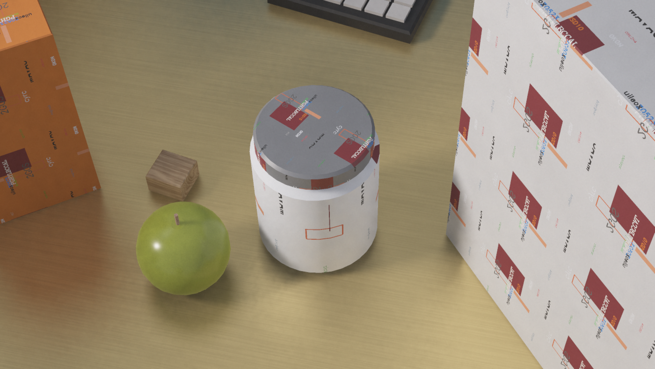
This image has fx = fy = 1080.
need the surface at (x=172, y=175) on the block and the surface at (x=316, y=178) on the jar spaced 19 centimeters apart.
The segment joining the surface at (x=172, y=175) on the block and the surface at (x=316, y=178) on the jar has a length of 16.1 centimeters.
